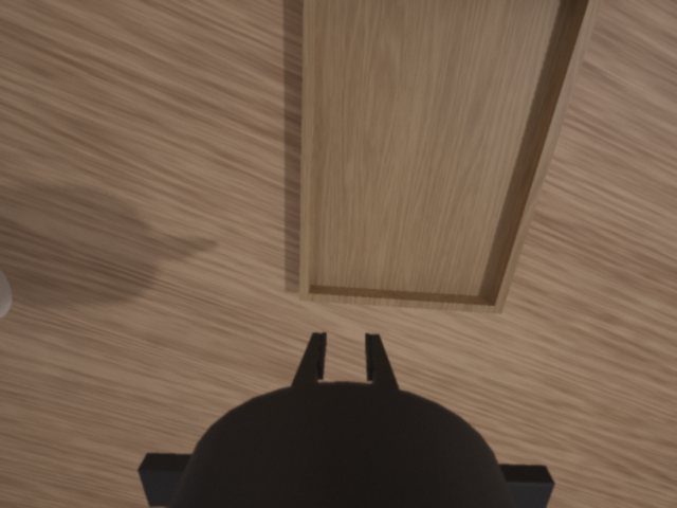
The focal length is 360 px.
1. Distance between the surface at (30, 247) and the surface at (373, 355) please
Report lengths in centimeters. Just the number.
30.6
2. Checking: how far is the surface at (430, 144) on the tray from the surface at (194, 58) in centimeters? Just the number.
16.2
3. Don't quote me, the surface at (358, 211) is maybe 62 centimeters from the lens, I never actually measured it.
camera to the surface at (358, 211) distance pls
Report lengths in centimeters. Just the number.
26.6
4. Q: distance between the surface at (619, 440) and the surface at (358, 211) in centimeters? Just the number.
37.3
